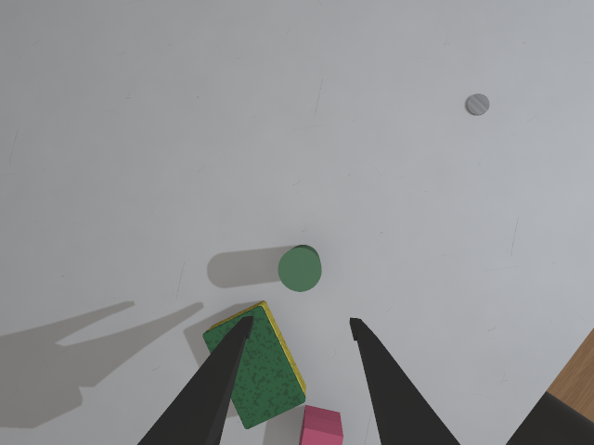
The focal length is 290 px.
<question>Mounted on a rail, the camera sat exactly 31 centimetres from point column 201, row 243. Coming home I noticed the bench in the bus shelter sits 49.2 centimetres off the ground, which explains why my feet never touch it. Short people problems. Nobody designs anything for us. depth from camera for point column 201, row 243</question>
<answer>The answer is 31 centimetres.</answer>
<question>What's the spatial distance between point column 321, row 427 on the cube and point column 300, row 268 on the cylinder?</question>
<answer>I get 15.8 centimetres.</answer>
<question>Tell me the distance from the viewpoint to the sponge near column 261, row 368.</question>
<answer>It's 27.3 centimetres away.</answer>
